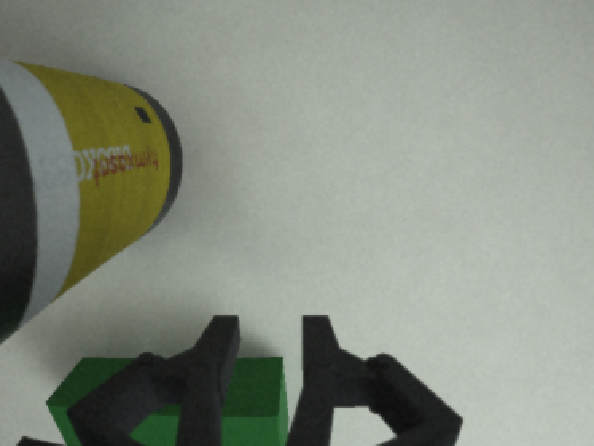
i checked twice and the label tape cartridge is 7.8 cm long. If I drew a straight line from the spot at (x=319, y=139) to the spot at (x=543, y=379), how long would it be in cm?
17.8 cm
